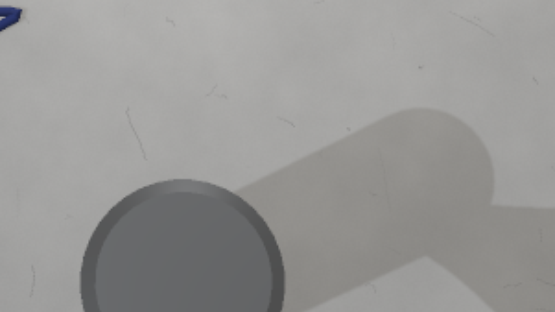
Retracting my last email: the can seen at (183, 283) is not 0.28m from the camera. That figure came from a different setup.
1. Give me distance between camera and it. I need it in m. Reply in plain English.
The range from the camera to the can seen at (183, 283) is 0.233m.
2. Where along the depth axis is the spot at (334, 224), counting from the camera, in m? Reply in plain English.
Relative to the camera, the spot at (334, 224) sits at a depth of 0.379m.
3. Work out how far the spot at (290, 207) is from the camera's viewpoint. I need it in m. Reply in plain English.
Seen from the camera, the spot at (290, 207) lies at a depth of 0.378m.
